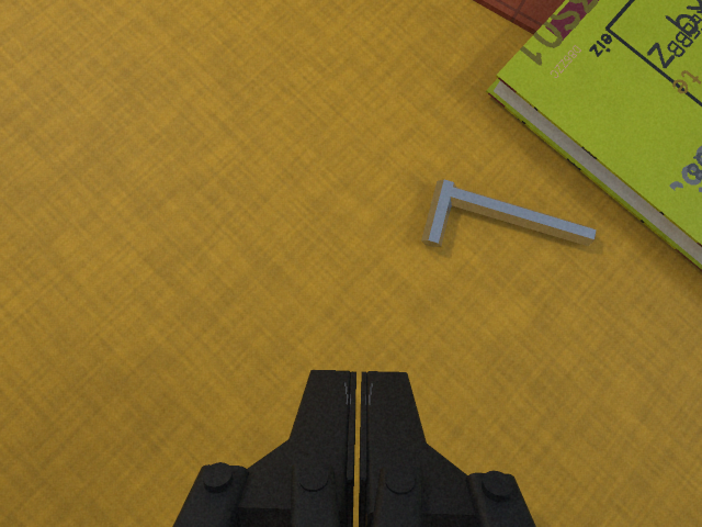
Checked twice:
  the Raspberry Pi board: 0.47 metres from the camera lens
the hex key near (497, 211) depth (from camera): 0.161 metres.
